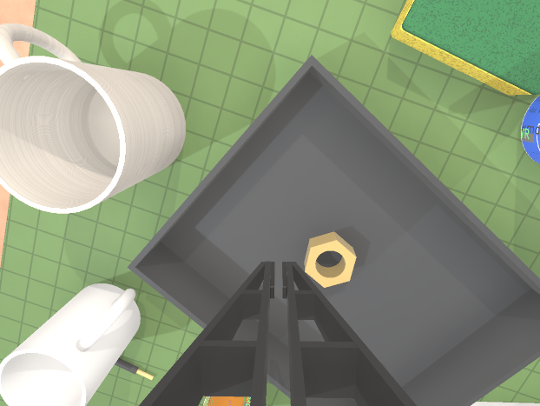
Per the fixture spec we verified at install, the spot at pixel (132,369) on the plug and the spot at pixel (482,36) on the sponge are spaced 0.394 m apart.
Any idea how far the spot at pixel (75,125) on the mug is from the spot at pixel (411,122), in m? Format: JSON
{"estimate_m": 0.254}

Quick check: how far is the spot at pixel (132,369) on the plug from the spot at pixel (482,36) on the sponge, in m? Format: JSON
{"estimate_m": 0.394}

